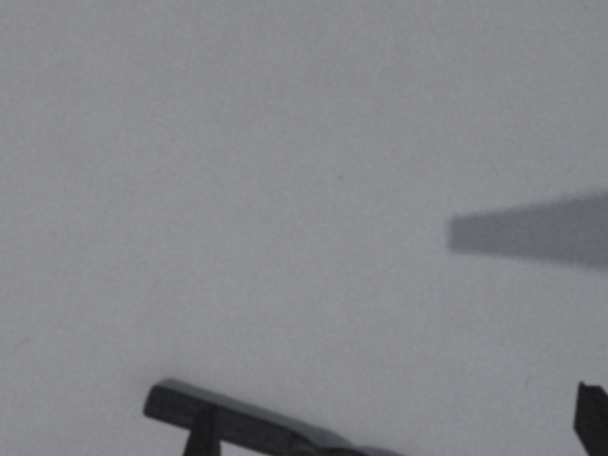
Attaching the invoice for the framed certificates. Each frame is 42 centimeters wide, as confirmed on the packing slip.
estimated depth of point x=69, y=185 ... 21 centimeters
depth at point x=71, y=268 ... 22 centimeters
